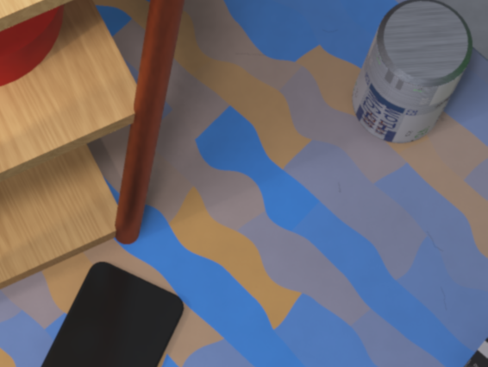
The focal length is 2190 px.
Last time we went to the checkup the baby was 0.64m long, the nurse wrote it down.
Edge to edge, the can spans 0.06m.
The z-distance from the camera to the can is 1.49m.
